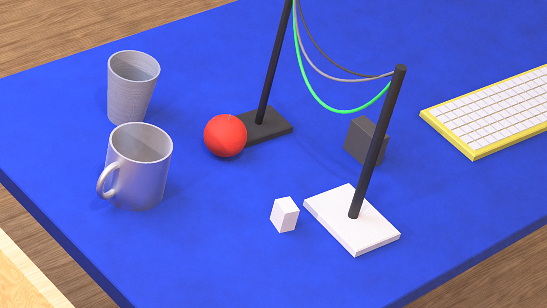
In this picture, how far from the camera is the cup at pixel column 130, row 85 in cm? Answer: 203
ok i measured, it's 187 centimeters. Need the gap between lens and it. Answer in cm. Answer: 187
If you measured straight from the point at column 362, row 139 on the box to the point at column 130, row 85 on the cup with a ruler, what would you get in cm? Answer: 35
